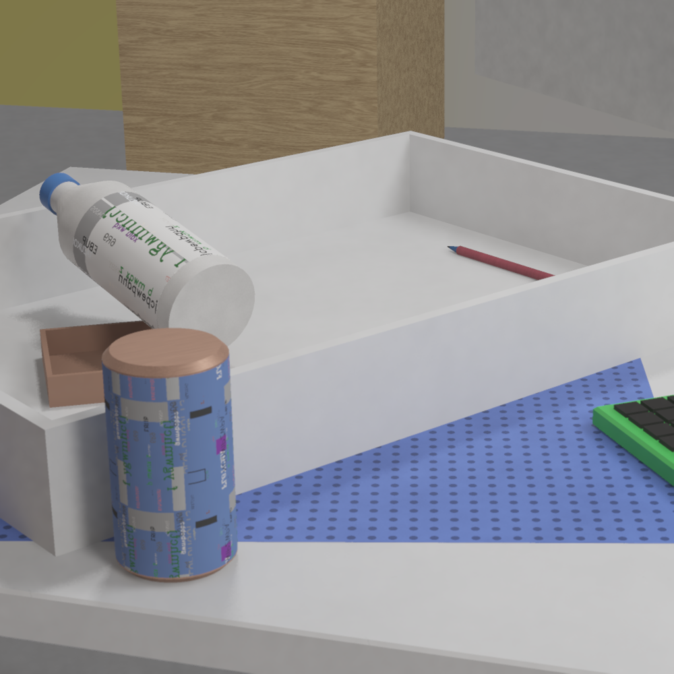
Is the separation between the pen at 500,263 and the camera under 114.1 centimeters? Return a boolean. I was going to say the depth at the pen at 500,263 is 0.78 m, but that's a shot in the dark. False
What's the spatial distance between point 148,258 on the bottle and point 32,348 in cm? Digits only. 14.5
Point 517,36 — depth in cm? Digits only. 621.2
